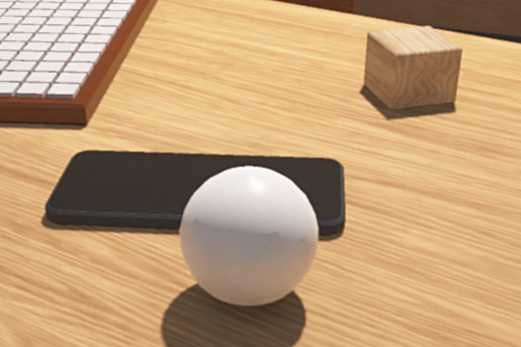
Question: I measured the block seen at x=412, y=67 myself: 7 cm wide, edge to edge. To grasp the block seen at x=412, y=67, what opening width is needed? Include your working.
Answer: Real span ~ 7.0 cm, as given
Answer: 7.0 cm
